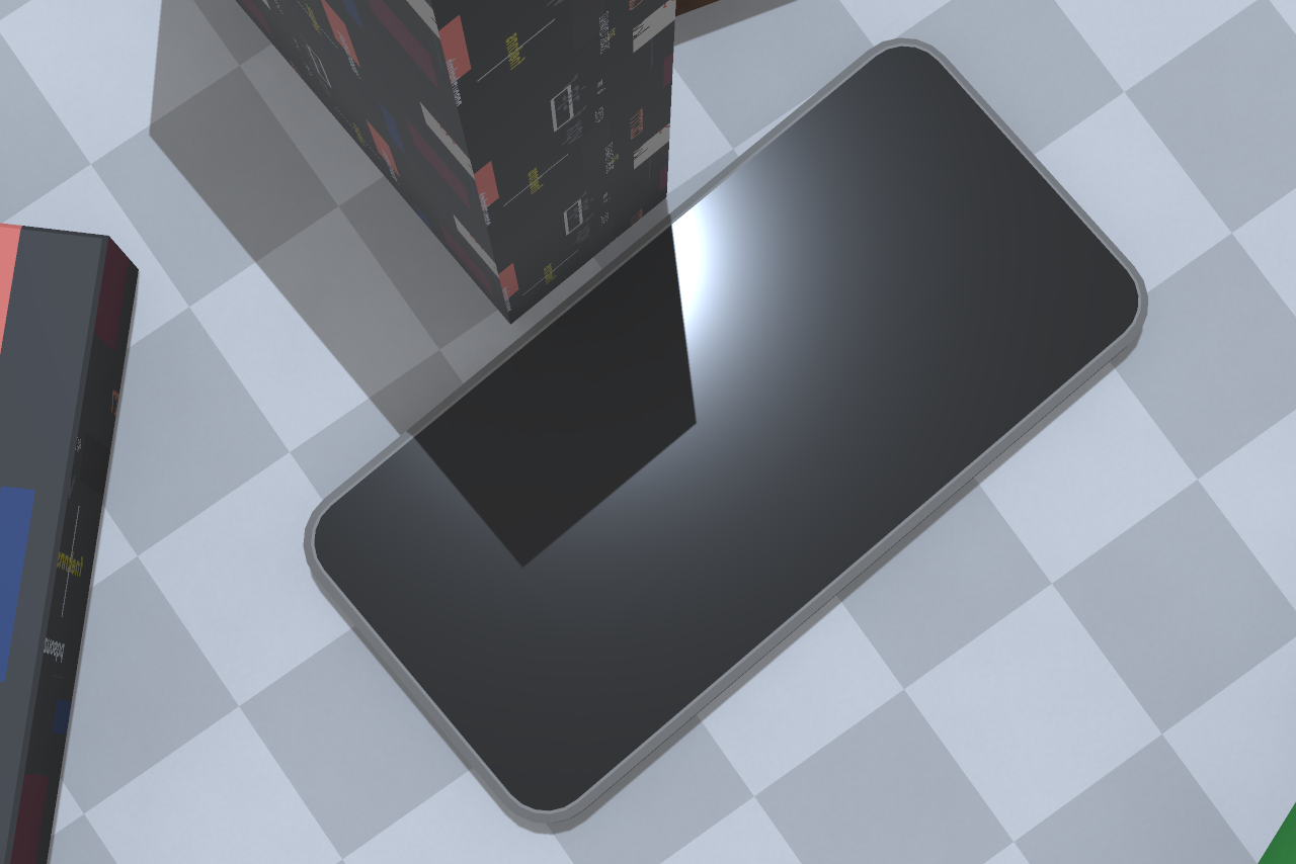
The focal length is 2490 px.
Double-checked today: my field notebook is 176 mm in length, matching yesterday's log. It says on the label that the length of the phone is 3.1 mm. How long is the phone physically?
It looks closer to 140 mm, so I'd double-check that 3.1 mm.
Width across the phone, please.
Around 68 mm
